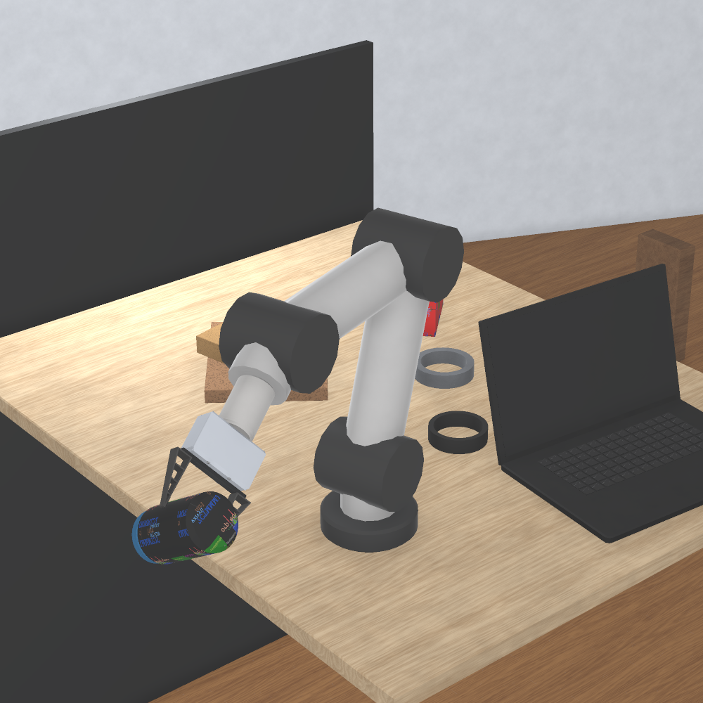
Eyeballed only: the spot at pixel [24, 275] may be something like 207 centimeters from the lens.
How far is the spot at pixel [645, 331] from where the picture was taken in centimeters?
Approximately 260 centimeters.
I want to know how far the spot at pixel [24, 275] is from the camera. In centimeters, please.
Approximately 288 centimeters.
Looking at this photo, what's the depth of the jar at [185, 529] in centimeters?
Approximately 192 centimeters.
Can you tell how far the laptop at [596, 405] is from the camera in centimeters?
Approximately 256 centimeters.
